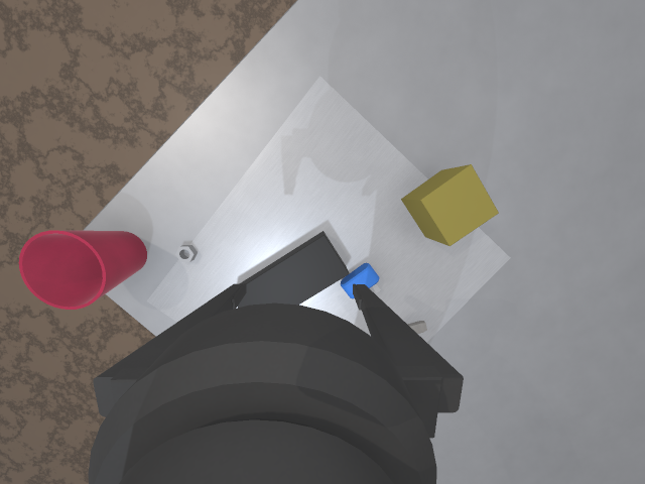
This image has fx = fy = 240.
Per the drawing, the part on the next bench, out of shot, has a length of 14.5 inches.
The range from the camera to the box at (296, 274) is 11.1 inches.
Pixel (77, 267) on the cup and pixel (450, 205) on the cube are 16.2 inches apart.
